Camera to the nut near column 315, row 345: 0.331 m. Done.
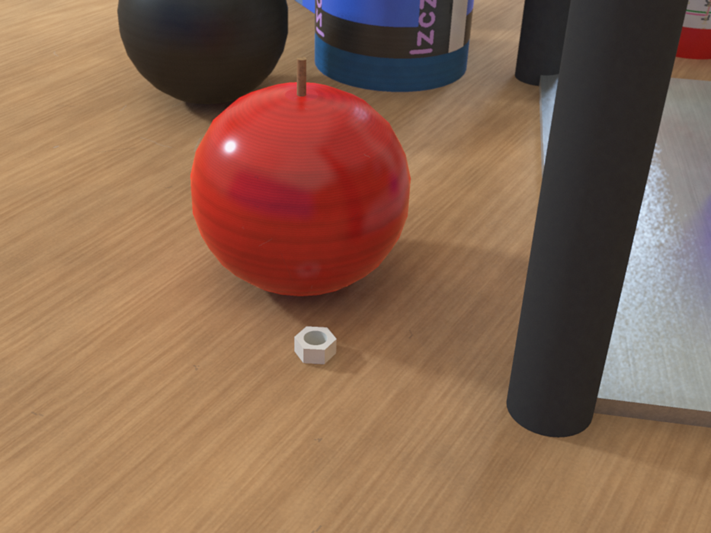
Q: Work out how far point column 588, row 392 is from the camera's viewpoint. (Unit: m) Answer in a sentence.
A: It's 0.299 m away.
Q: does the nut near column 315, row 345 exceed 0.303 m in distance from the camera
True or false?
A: true
